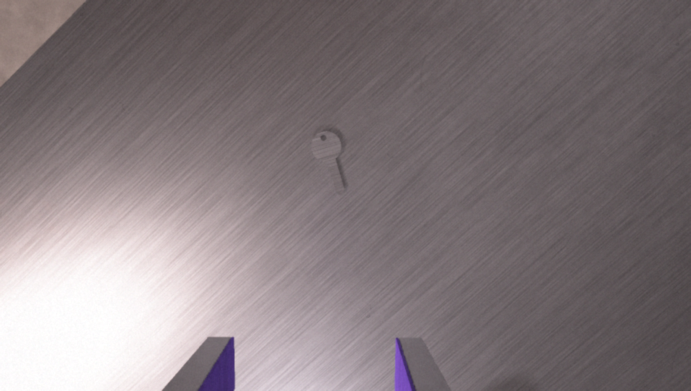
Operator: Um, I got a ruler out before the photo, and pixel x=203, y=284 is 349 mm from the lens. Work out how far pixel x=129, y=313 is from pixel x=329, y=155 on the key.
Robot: about 236 mm
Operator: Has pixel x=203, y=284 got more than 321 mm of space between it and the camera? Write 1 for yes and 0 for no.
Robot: 1
